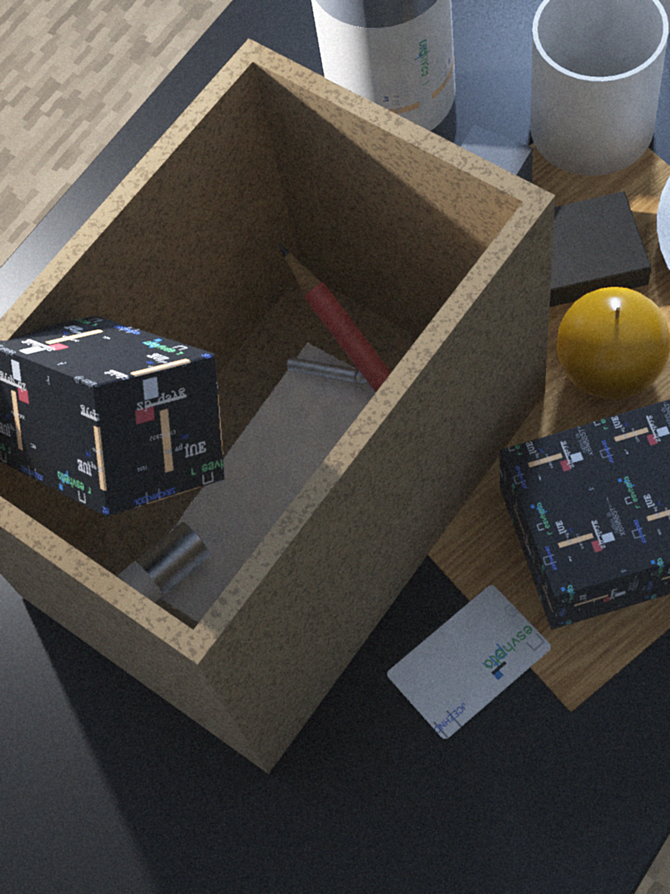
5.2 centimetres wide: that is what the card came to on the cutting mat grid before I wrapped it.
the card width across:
5.2 centimetres
